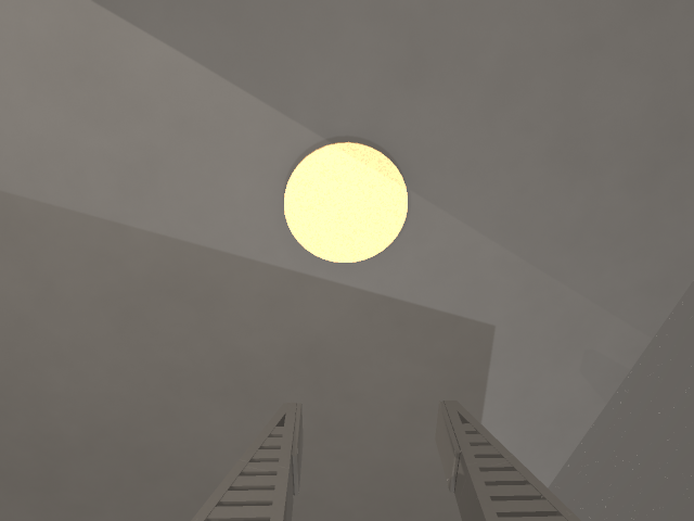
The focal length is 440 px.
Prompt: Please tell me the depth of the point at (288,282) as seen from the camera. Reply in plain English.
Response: 35.6 cm, roughly.

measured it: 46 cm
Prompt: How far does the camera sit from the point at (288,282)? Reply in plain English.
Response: The camera is 46 cm from the point at (288,282).

